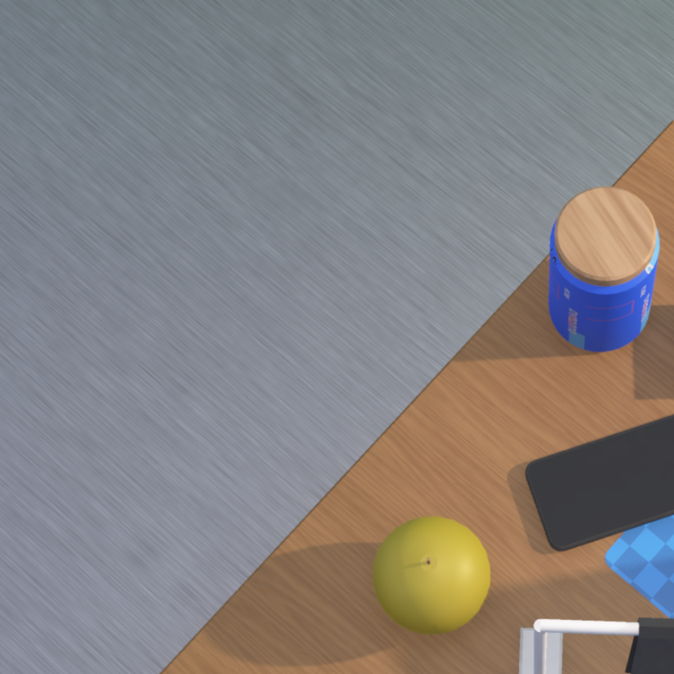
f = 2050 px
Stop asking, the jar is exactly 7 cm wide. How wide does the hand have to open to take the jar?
7 cm
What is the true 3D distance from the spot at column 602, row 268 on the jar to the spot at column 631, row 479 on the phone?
about 17 cm
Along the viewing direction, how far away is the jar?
about 134 cm
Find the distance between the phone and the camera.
about 143 cm
